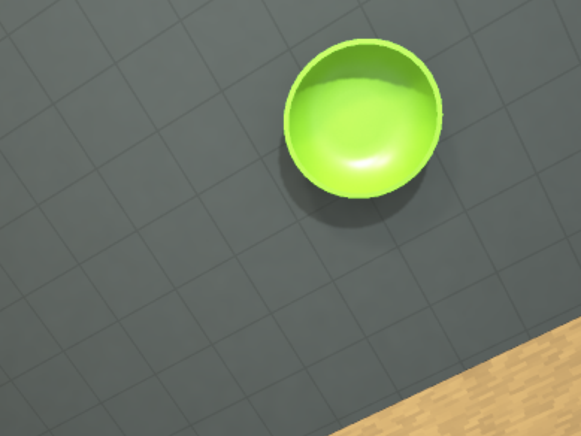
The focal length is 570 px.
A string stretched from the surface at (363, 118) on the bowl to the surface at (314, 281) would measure 4.6 inches.
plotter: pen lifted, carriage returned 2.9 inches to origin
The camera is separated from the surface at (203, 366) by 16.5 inches.
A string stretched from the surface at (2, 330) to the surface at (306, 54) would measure 11.7 inches.
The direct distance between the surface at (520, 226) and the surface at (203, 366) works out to 9.6 inches.
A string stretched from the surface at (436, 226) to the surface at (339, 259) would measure 2.7 inches.
